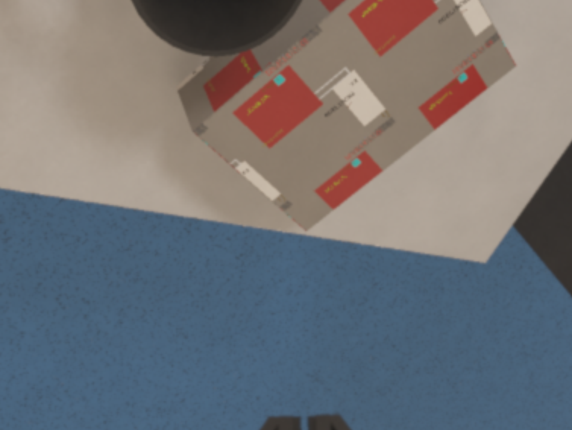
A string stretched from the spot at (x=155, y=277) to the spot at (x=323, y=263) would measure 401 millimetres.
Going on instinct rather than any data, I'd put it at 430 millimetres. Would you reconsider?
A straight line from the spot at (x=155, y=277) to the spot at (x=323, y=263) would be 401 millimetres long.
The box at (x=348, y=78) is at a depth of 432 millimetres.
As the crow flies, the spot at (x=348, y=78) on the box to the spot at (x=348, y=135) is 42 millimetres.
